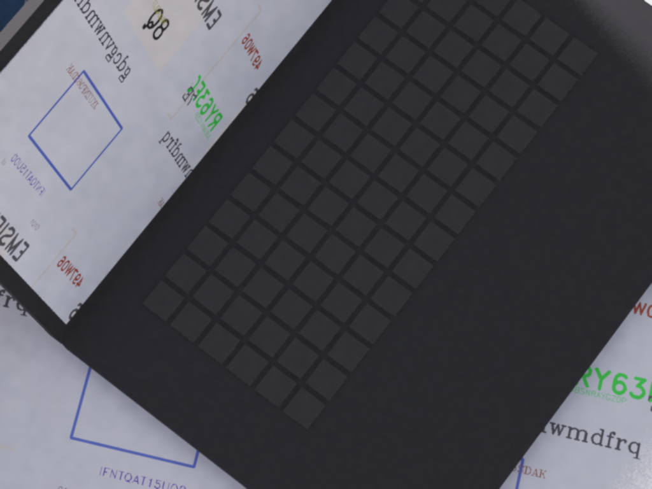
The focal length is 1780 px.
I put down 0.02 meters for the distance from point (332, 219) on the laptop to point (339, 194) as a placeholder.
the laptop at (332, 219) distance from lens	0.958 meters
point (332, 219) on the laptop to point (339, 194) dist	0.015 meters
